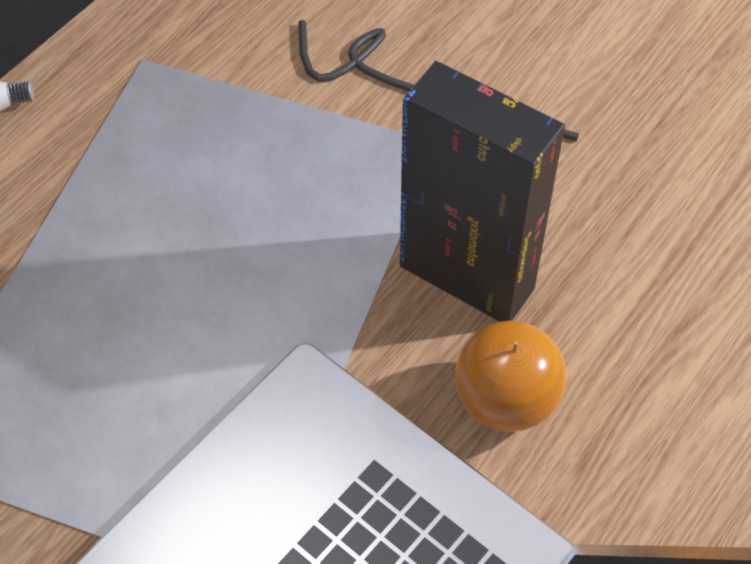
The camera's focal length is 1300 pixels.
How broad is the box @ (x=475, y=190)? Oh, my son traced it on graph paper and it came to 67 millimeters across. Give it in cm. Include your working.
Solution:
Physical size = 6.7 cm (given)
So the width is 6.7 cm.
